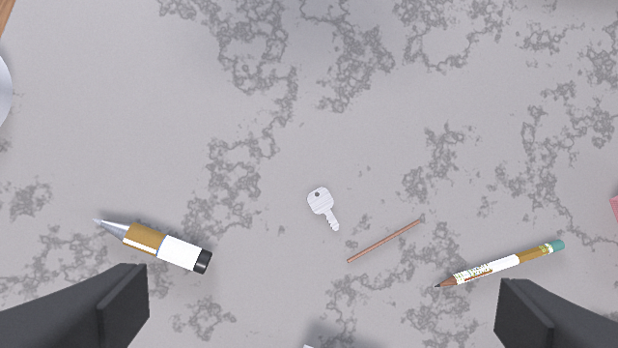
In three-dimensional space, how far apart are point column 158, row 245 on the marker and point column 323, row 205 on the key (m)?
0.129 m.
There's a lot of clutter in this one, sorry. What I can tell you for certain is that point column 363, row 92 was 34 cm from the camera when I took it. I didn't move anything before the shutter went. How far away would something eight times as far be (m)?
2.72 m.
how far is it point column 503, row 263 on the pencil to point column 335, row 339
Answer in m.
0.157 m.
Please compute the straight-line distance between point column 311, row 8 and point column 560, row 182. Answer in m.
0.27 m.
